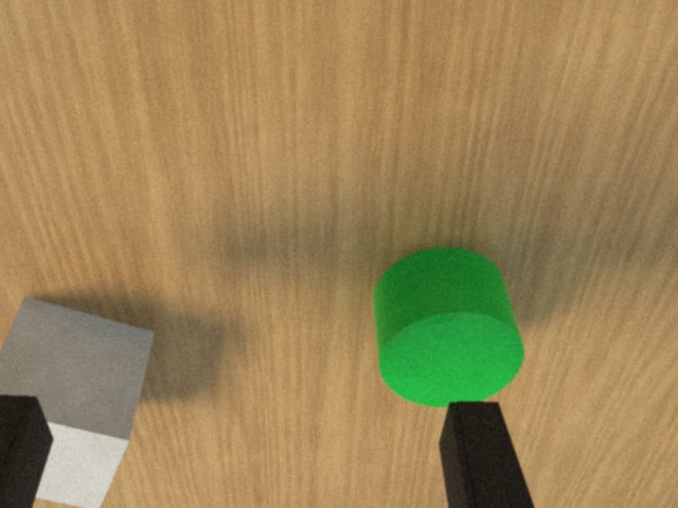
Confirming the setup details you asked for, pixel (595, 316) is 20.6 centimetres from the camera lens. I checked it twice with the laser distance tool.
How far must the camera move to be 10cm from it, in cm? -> 10.6
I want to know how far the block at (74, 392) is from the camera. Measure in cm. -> 18
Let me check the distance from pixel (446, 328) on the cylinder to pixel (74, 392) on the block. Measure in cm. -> 9.7
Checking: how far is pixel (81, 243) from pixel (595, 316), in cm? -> 14.6
